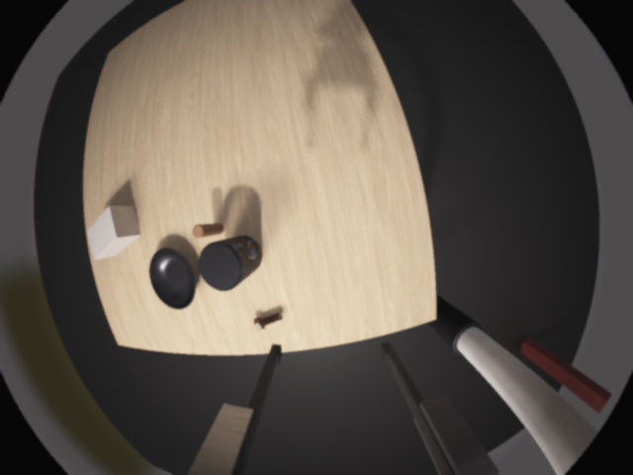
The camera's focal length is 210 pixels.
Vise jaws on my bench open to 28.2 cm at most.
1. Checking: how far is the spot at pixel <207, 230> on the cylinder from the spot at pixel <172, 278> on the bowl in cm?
18.9 cm
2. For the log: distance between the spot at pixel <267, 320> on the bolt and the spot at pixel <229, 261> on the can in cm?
16.3 cm
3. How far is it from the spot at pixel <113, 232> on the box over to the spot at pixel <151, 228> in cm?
9.7 cm
